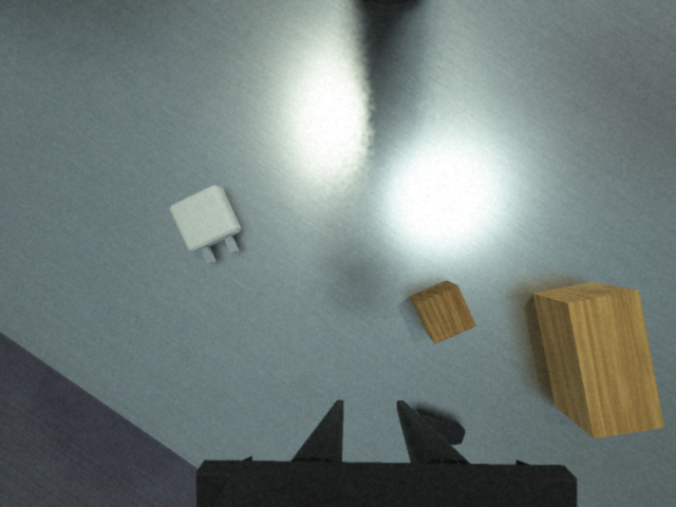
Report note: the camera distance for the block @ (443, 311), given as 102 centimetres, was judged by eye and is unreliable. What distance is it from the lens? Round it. 24 centimetres.
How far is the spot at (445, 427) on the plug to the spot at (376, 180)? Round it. 21 centimetres.
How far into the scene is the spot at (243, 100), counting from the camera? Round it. 28 centimetres.
